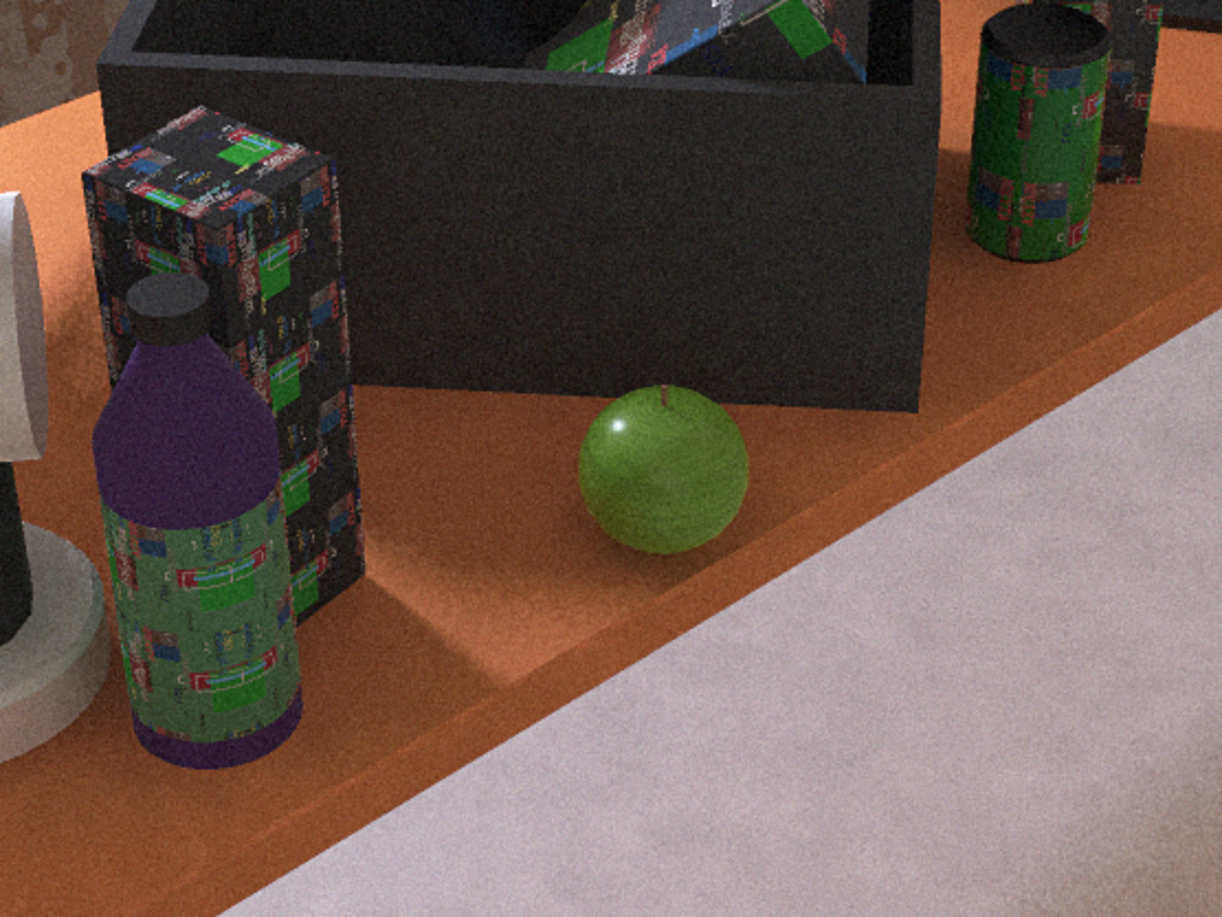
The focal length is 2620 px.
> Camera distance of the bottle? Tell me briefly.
98.2 cm from the camera.
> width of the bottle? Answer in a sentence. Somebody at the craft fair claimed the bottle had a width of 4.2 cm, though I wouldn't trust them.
That'd be about 6.8 cm.
